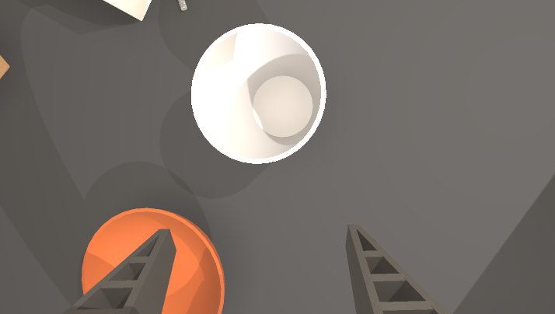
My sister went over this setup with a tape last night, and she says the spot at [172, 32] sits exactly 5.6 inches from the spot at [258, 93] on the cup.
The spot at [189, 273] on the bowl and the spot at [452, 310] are 12.9 inches apart.
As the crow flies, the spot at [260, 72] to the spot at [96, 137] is 10 inches.
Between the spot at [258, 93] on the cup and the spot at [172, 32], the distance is 5.6 inches.
